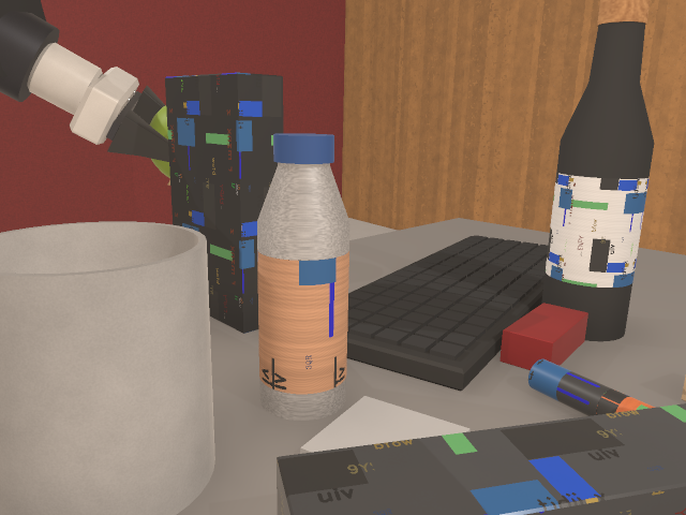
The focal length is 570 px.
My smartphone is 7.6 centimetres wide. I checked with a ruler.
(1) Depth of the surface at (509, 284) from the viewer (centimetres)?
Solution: 48.1 centimetres.
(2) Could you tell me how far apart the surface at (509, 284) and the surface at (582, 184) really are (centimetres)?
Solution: 12.4 centimetres.
